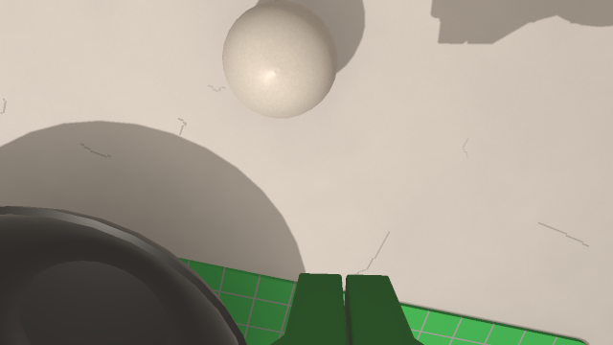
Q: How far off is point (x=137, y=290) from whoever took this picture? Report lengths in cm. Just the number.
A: 21.8
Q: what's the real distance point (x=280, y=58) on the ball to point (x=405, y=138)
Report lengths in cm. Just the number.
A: 7.4
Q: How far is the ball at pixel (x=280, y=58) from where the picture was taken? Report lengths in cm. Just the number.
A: 14.6
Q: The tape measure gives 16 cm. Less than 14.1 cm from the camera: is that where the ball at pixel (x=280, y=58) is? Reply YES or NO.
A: NO.
